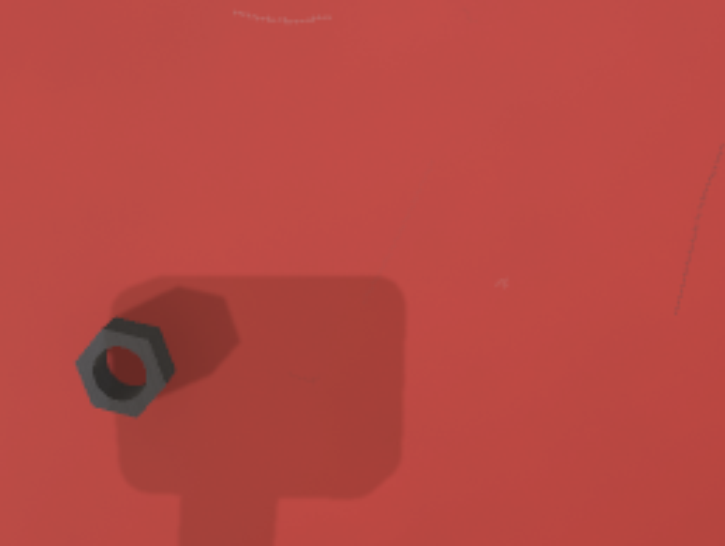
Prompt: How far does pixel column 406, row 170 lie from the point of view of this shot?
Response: 6.2 inches

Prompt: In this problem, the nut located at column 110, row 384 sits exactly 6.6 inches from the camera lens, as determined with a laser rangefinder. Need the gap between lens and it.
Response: 6.6 inches

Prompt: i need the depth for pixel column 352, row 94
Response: 6.2 inches

